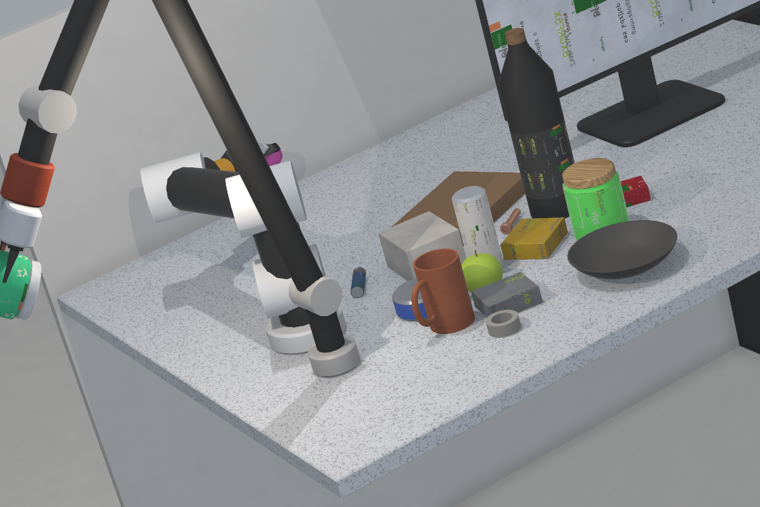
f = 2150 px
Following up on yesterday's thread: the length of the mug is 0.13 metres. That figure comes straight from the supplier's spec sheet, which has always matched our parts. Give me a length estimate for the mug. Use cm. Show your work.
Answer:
Actual span ≈ 13.0 cm, as given
So the length is 13.0 cm.
